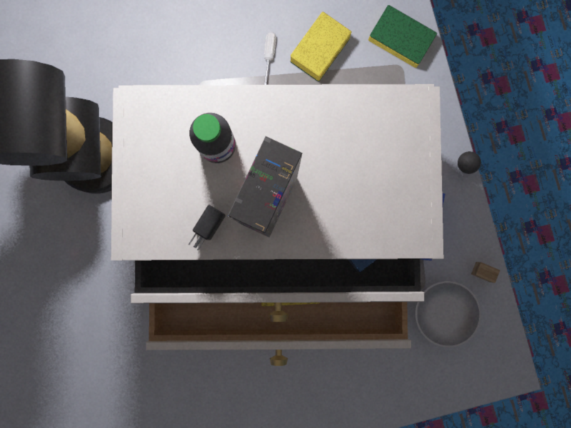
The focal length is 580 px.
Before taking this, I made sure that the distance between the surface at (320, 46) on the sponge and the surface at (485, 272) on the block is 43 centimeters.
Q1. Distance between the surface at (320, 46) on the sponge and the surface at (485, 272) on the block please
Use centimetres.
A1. 43

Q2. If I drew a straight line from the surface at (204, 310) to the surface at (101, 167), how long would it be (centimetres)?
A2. 26.4

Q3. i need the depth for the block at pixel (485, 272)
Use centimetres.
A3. 88.5

